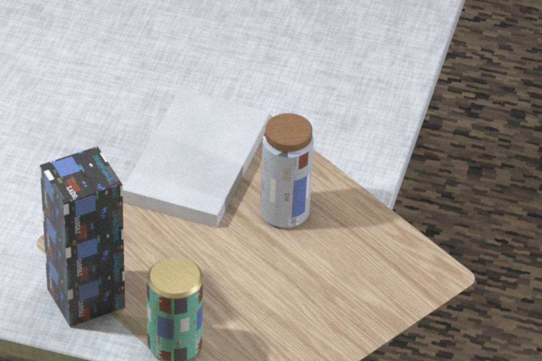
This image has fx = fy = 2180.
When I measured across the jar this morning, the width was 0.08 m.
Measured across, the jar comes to 0.08 m.
